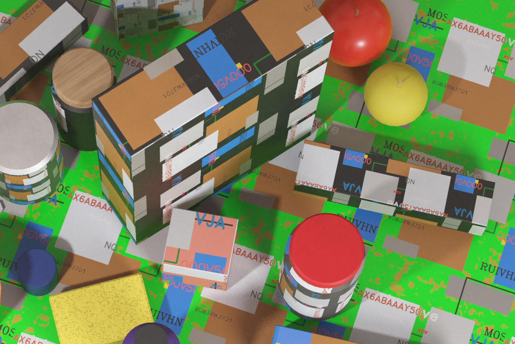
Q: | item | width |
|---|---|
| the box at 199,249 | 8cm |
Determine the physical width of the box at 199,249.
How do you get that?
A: True span = 8.0 cm (as stated)
Answer: 8.0 cm
